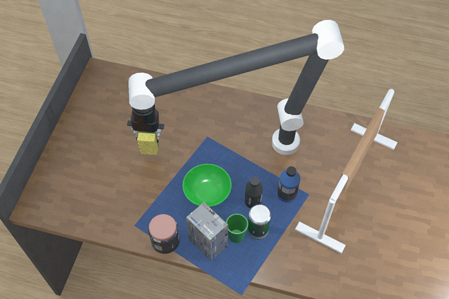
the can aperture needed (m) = 0.06
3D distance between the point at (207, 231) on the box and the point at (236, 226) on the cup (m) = 0.18
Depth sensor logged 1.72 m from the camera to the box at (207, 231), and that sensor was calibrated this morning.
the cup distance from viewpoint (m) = 1.88
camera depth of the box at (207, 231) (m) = 1.72
